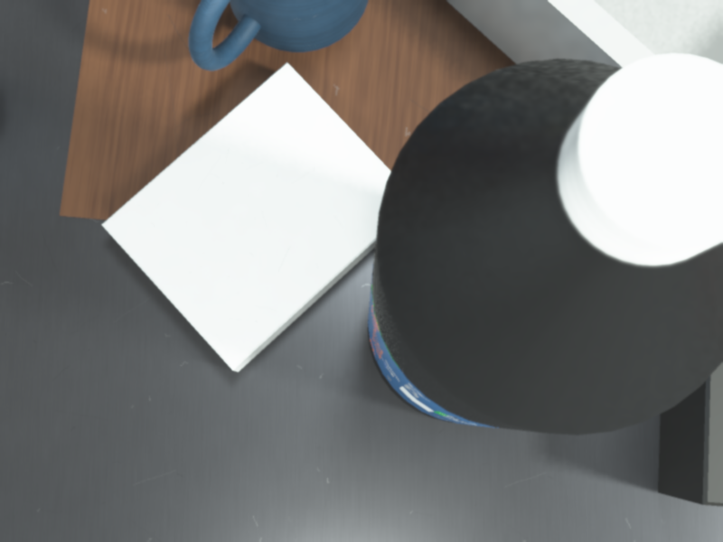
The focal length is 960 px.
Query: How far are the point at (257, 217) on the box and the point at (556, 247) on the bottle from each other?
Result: 282 millimeters
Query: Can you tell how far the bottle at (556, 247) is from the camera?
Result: 170 millimeters
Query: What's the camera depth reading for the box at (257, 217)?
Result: 439 millimeters
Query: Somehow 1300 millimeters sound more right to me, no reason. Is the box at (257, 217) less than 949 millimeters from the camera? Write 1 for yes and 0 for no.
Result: 1
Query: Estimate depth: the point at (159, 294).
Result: 455 millimeters
